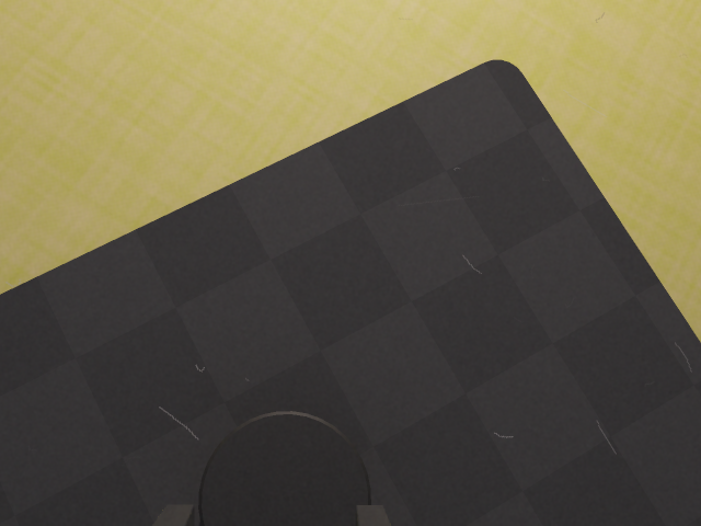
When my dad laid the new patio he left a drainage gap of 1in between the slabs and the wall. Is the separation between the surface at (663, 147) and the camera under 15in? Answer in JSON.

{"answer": true}

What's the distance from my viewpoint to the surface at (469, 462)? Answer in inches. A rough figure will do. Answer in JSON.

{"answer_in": 11}

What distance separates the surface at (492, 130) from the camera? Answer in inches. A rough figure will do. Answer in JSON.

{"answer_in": 13}

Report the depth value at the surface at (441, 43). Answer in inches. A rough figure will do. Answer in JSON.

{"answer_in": 13}

